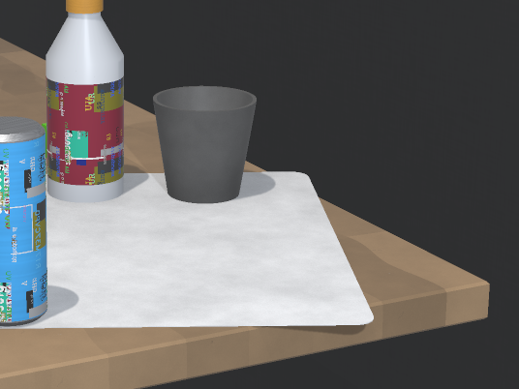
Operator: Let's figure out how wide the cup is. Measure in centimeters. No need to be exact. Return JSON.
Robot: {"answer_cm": 7}
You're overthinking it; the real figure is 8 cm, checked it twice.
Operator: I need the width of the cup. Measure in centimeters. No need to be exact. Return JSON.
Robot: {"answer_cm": 8}
